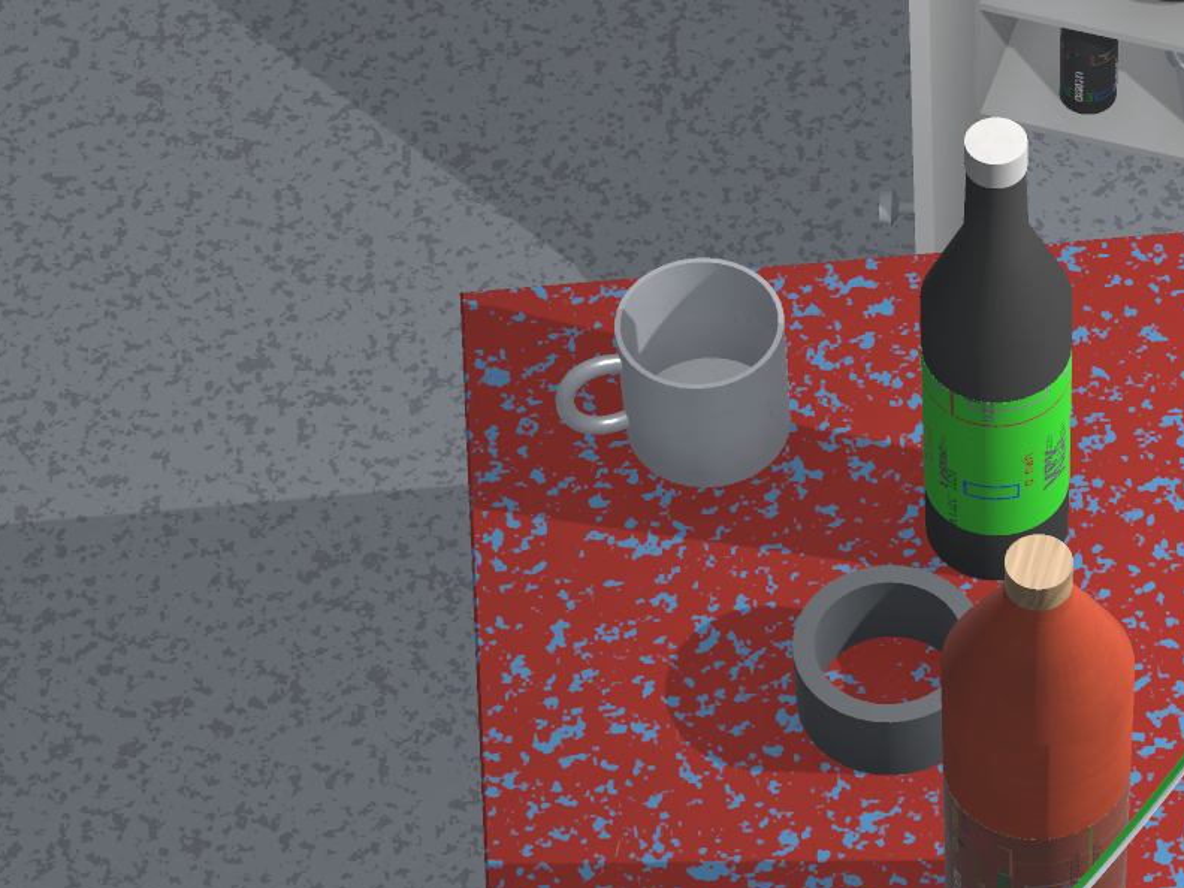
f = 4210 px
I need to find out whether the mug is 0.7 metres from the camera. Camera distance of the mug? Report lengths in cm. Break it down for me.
Real size: about 10.5 cm
Opposite edges: (615, 323), (789, 418)
Size in the image = sqrt((789 - 615)^2 + (418 - 323)^2) = 198 px
Distance from the camera = focal length * real size / size in the image = 4210 * 10.5 / 198 = 223.3 cm
